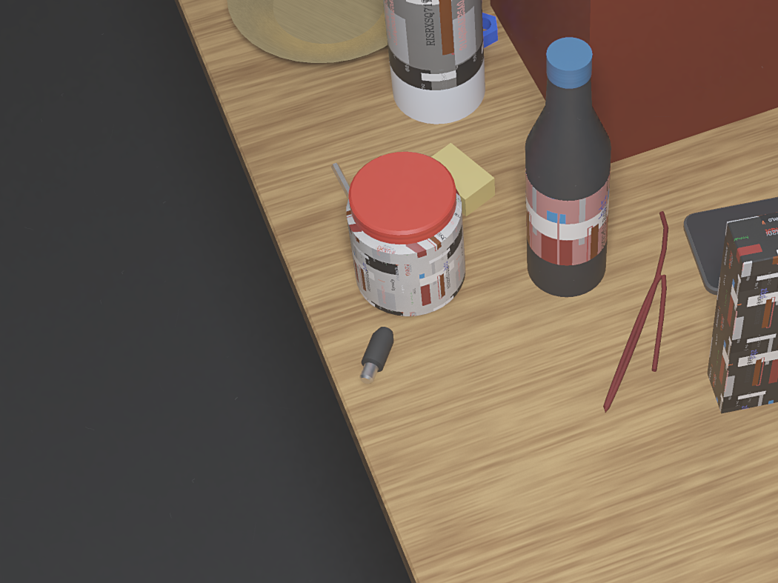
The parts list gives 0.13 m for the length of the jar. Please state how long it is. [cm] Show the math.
True size = 13.0 cm (given)
There's nothing to calculate: the length is 13.0 cm.
